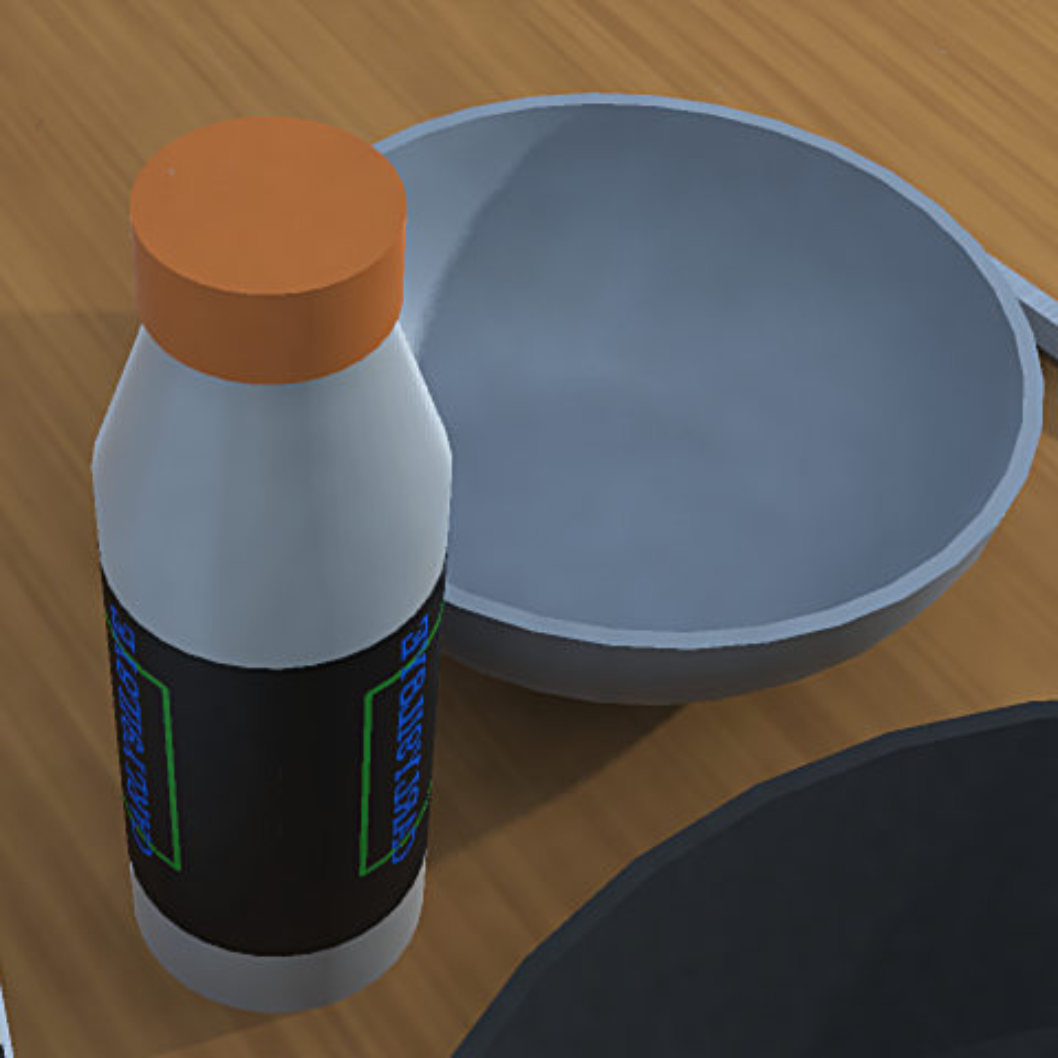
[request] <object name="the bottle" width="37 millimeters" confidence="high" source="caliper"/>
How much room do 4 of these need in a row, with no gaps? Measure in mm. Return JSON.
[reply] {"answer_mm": 148}
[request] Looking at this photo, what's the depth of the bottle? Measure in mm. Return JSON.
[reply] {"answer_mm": 234}
